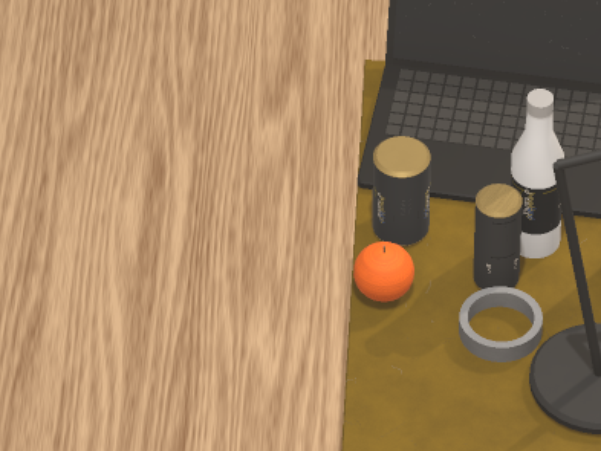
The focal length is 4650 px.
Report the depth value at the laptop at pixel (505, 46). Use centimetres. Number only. 553
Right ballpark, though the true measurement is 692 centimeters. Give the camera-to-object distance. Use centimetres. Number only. 692
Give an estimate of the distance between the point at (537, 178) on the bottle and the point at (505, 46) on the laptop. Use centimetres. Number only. 39
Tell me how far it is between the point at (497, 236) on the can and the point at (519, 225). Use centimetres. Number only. 4
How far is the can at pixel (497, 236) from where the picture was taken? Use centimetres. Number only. 657
